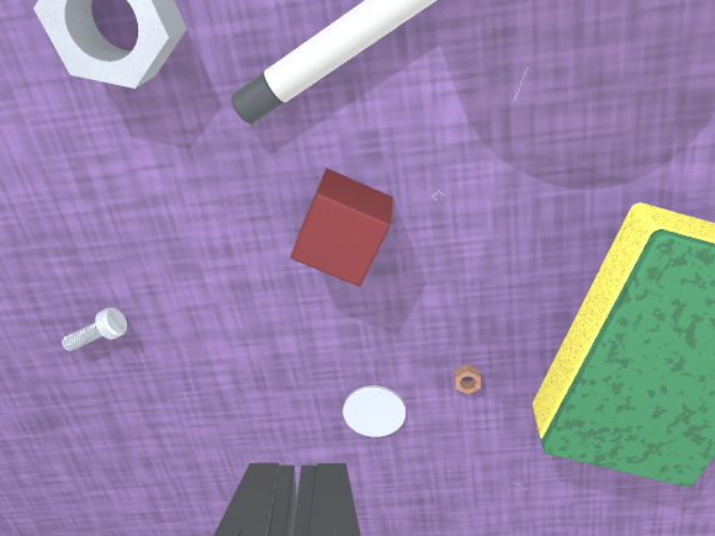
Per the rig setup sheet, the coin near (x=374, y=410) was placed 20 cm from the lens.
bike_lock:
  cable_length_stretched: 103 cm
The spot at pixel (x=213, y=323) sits 19 cm from the camera.
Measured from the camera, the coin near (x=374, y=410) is 20 cm away.
